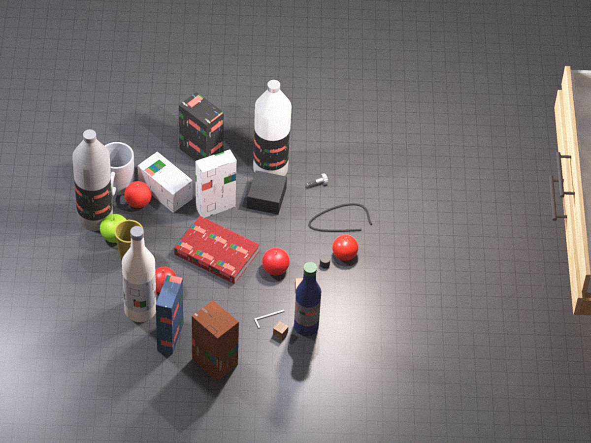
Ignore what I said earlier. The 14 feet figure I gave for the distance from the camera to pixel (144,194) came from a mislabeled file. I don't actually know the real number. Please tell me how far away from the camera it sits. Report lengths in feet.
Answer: Maybe 16.4 feet.
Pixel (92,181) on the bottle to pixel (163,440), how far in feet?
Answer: Somewhere around 2.2 feet.
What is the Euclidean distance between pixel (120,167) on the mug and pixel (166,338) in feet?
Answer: Just about 1.6 feet.
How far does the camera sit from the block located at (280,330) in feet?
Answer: 15.7 feet from the camera.
